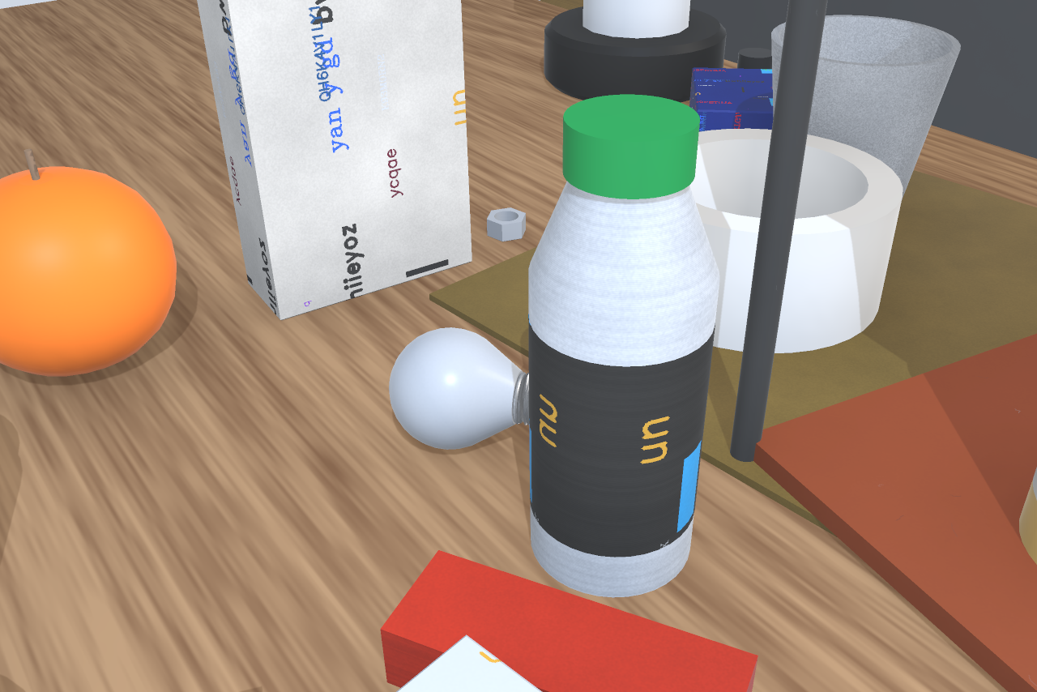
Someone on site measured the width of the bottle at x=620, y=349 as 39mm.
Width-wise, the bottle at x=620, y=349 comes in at 39mm.
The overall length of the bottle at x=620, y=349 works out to 116mm.
